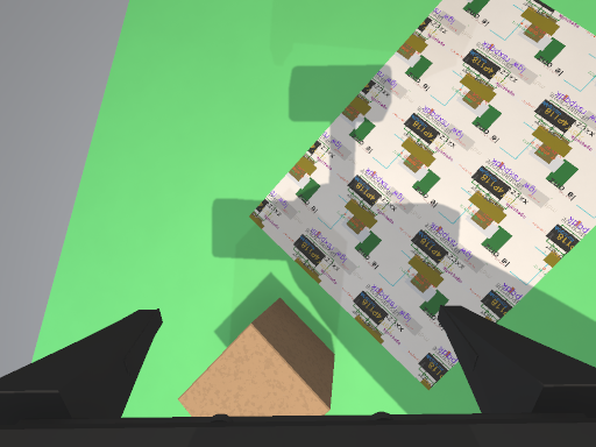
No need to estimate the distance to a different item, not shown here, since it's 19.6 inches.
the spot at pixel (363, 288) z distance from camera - 9.4 inches
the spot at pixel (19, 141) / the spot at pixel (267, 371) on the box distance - 78.5 inches
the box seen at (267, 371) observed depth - 6.6 inches
